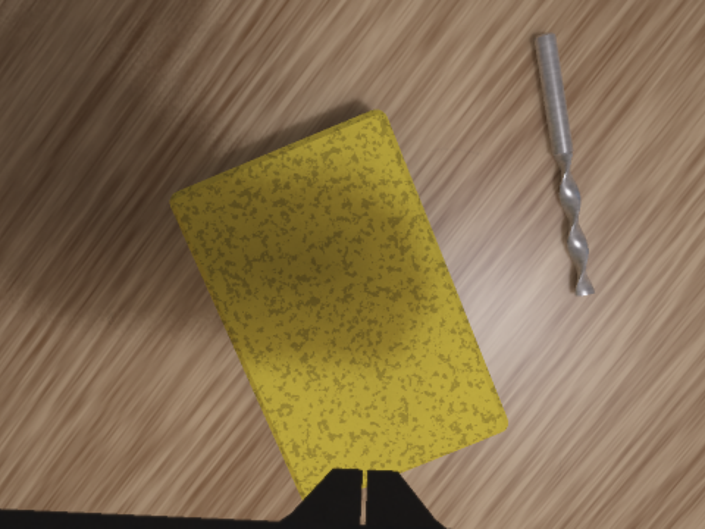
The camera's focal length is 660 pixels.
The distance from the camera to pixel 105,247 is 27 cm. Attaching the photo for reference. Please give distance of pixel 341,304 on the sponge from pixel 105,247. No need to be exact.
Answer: 10 cm
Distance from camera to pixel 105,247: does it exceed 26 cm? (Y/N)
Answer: Y
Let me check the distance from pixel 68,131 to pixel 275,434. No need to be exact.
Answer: 15 cm
